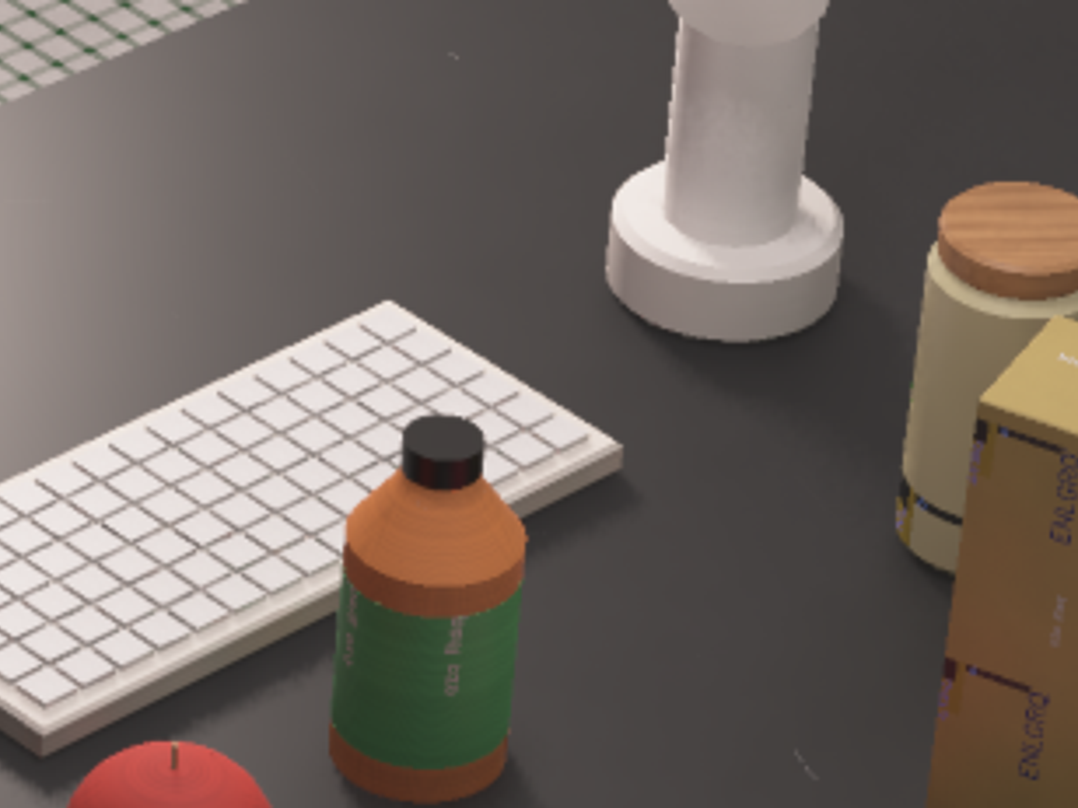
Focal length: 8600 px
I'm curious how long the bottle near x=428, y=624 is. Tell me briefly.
0.15 m end to end.
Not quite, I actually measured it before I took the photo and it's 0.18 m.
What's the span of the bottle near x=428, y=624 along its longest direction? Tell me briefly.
0.18 m, going by the figure you gave.
